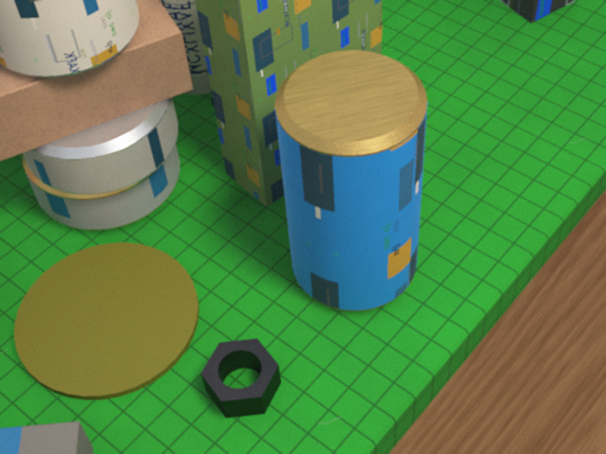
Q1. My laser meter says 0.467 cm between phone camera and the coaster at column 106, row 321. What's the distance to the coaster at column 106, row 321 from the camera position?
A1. 0.467 cm can't be right. It looks like about 0.467 metres.

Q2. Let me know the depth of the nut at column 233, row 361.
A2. 0.442 metres.

